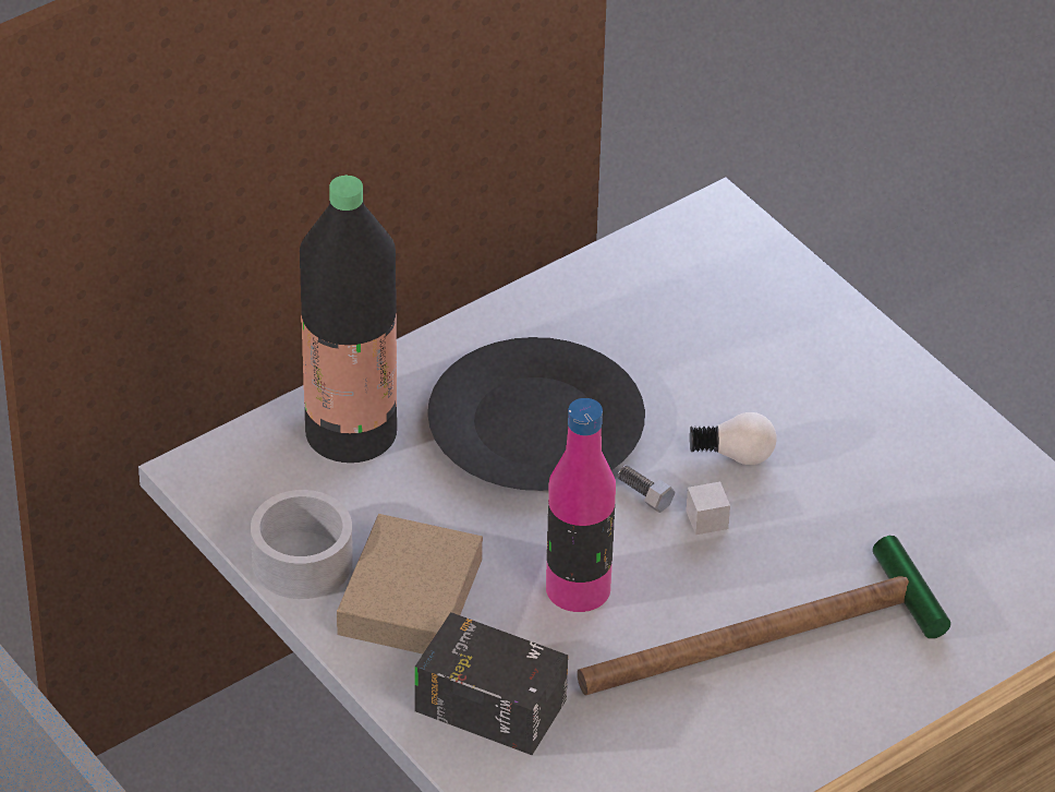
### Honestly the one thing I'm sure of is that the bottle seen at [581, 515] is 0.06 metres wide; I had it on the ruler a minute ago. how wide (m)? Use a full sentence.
The width across the bottle seen at [581, 515] works out to 0.06 metres.

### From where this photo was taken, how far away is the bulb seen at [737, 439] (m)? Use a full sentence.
The bulb seen at [737, 439] is at a depth of 3.75 metres.

